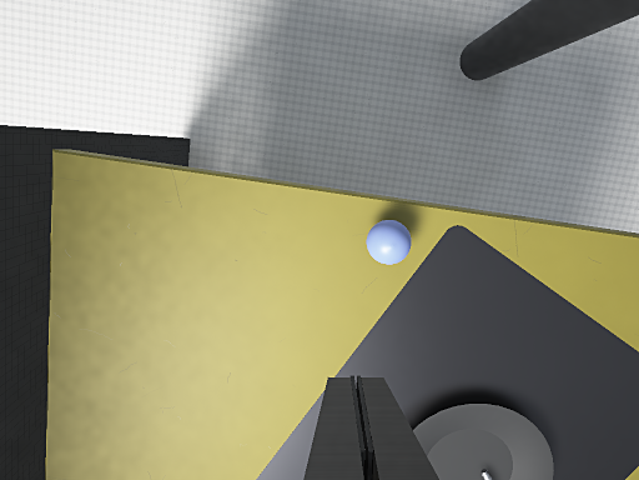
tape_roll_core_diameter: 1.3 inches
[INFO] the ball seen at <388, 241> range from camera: 14 inches
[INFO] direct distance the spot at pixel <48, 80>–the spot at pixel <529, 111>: 45 inches
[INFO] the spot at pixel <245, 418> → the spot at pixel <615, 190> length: 43 inches
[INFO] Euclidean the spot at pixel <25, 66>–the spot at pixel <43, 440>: 34 inches
